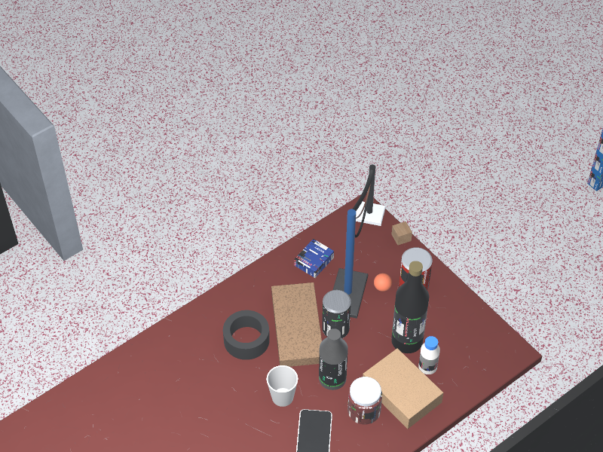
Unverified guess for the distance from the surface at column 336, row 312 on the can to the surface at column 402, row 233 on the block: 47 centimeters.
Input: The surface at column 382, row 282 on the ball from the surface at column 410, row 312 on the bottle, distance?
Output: 23 centimeters
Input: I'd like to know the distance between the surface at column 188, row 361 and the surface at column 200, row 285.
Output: 90 centimeters
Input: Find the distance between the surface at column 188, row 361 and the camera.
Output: 297 centimeters
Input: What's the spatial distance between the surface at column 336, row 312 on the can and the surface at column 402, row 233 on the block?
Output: 35 centimeters
